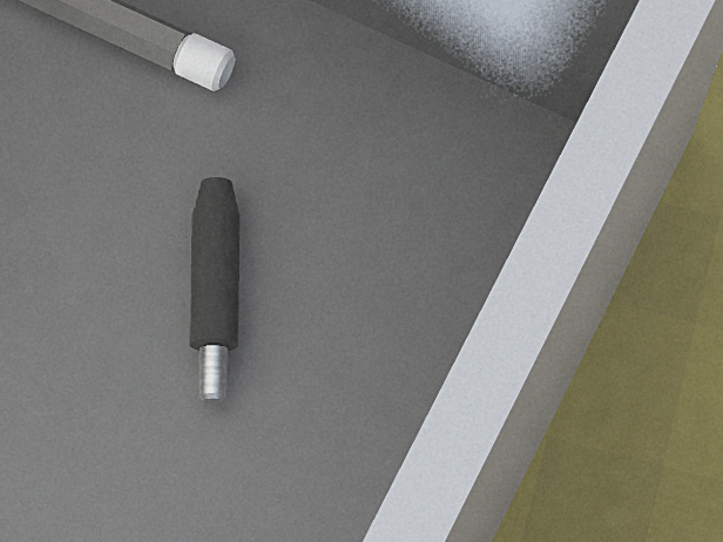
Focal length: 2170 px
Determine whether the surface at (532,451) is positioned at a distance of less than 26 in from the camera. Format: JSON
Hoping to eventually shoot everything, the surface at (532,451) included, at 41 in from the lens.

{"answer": true}

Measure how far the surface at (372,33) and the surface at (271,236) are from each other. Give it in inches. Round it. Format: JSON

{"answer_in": 2}

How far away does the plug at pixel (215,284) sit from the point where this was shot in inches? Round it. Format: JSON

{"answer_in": 16}

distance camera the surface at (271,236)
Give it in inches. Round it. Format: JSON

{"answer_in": 17}

